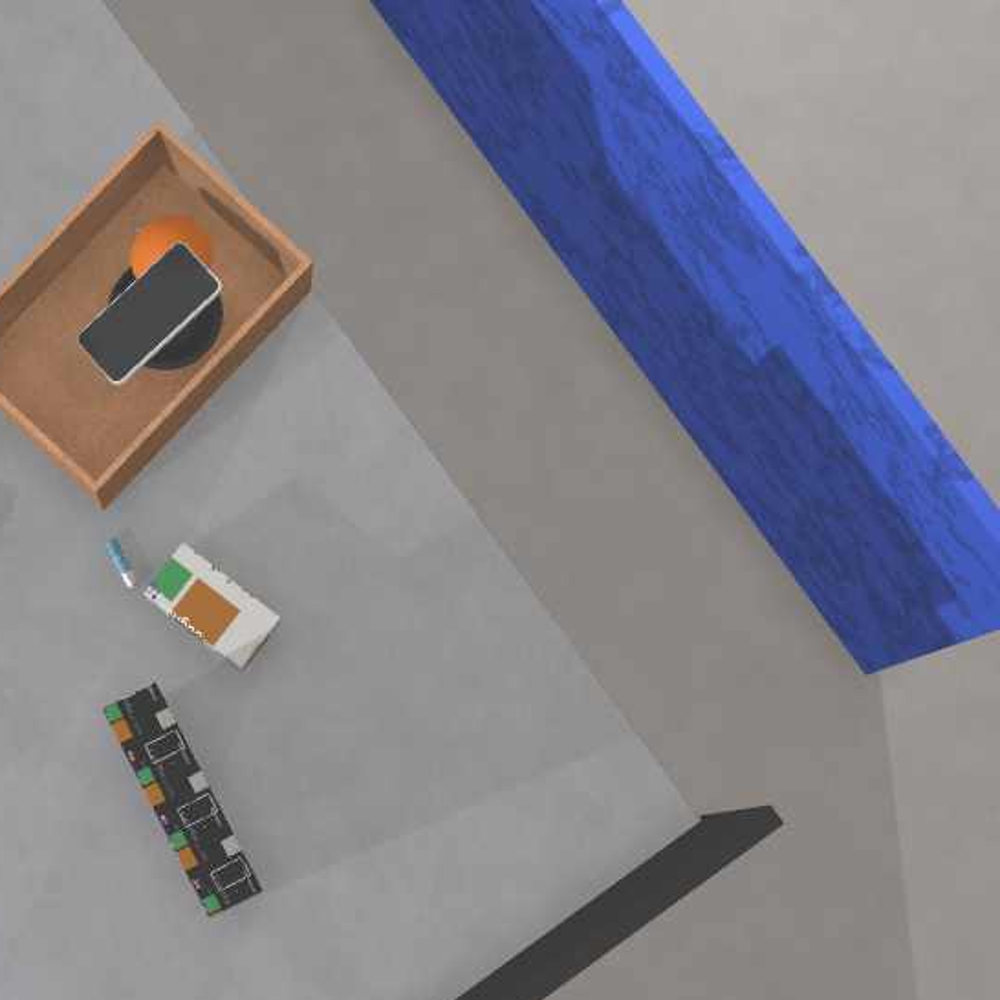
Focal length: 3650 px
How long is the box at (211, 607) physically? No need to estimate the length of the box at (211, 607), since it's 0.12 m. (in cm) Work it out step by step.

Real size: about 12.0 cm (given)
Answer: 12.0 cm
